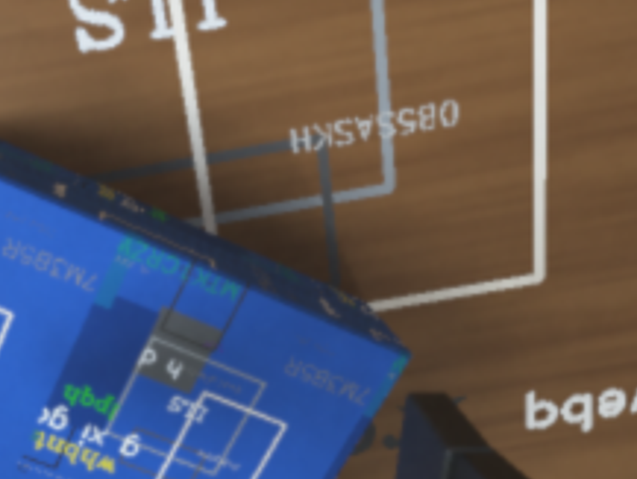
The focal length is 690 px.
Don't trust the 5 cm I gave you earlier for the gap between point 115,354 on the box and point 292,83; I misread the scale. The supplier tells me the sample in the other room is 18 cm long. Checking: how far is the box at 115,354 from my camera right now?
Roughly 12 cm.
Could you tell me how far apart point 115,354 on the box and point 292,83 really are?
Roughly 7 cm.
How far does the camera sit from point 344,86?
Roughly 15 cm.
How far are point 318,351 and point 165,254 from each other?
Roughly 3 cm.
